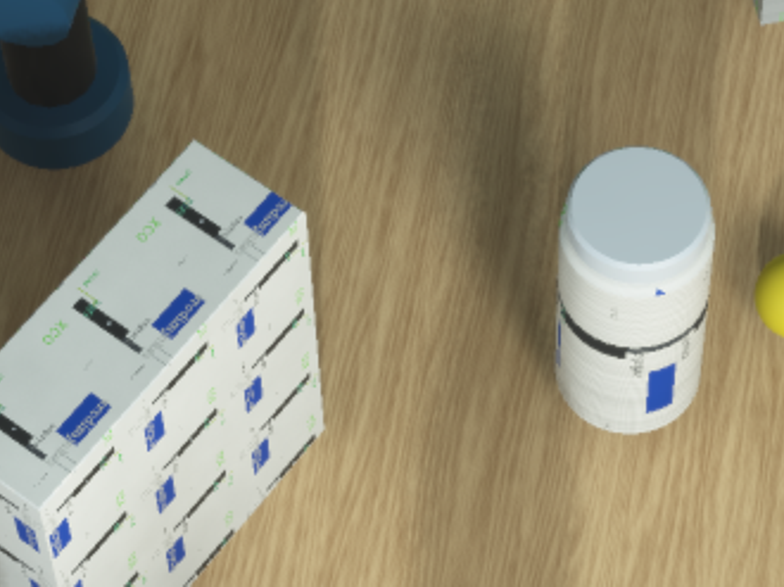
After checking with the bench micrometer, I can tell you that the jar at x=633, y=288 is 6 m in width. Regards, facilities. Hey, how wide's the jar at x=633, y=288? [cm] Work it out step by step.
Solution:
6 m can't be right, so I'll go by the picture.
Depth ≈ 151.7 cm
Endpoints: (559, 286), (709, 291)
Apparent span = √((709 − 559)² + (291 − 286)²) = 150 px
Focal length ≈ 3630 px
Actual span = depth × apparent span ÷ focal length = 151.7 × 150 ÷ 3630 = 6.3 cm
